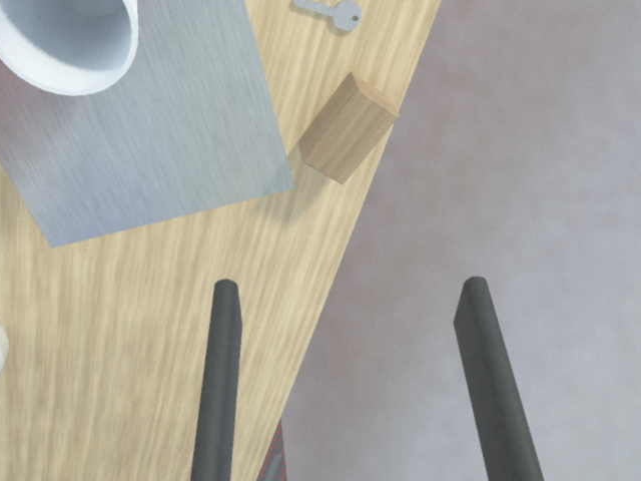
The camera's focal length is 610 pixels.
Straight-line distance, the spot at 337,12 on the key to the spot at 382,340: 69.3 centimetres.
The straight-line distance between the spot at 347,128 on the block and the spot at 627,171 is 28.2 centimetres.
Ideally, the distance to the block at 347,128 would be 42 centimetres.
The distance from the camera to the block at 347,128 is 43.2 centimetres.
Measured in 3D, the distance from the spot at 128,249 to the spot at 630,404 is 43.4 centimetres.
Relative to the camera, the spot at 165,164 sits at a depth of 46.7 centimetres.
